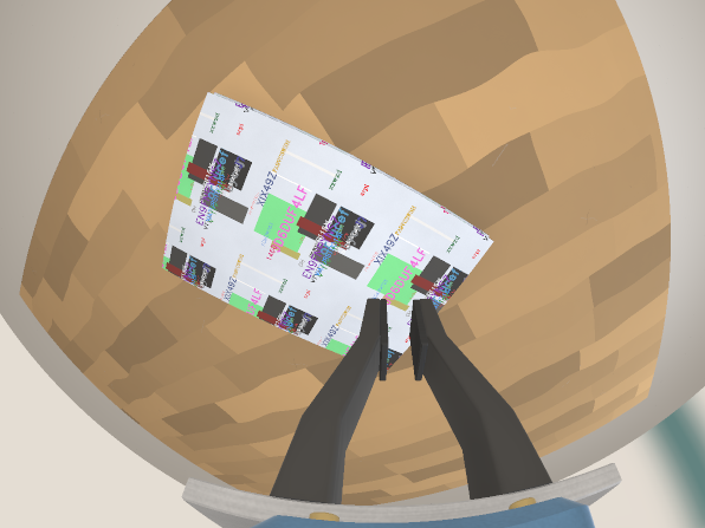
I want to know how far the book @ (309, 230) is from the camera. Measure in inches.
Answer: approx. 8.3 inches
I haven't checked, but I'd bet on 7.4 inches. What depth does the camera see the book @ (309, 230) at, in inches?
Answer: approx. 8.3 inches
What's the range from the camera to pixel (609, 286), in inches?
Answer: approx. 9 inches
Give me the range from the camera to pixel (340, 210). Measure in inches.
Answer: approx. 8 inches
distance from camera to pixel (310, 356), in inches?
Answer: approx. 11.2 inches
